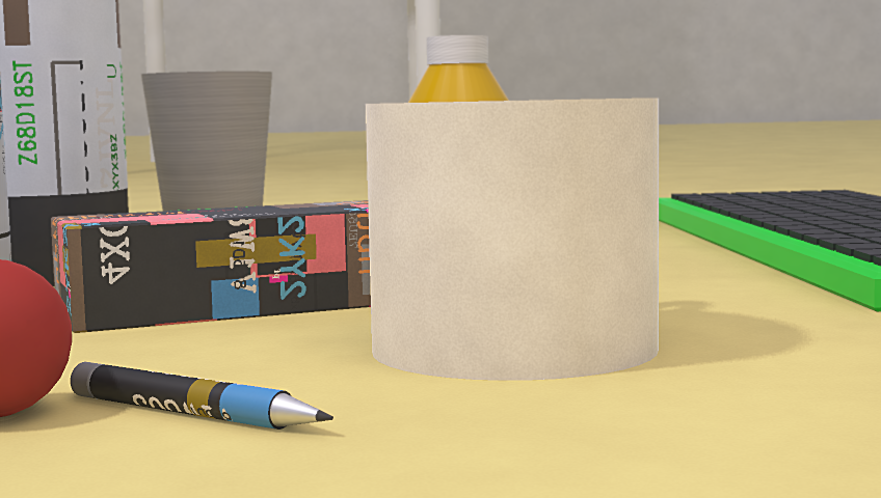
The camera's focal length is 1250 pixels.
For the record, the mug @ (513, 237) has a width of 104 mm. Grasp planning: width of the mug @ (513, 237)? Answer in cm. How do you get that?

True size ≈ 10.4 cm, as given
So the width is 10.4 cm.
